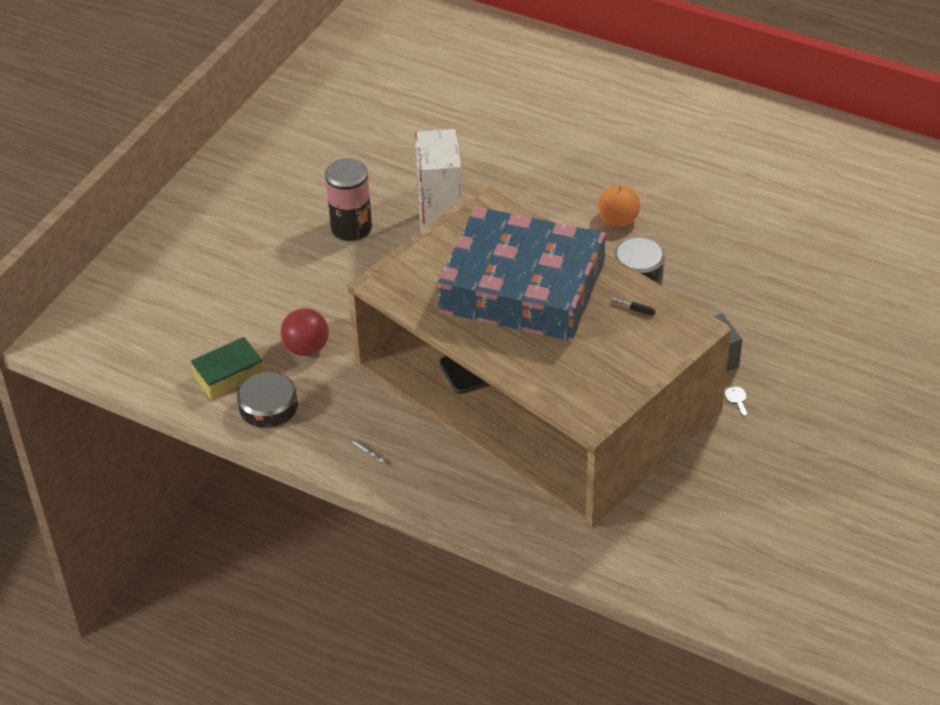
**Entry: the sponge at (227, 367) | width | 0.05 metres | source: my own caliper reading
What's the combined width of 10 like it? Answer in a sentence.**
That comes to 0.5 metres.

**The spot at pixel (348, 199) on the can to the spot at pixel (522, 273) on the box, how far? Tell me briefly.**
Straight line: 0.33 metres.

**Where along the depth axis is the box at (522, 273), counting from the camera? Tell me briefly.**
2.01 metres.

